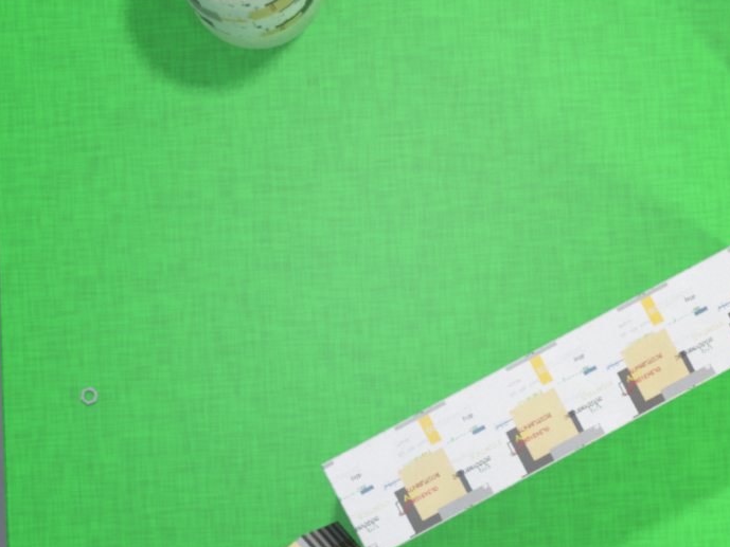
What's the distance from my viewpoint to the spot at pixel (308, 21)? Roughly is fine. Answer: About 1.5 m.
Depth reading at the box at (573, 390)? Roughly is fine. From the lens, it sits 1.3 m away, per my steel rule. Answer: It's 1.3 m, as stated.
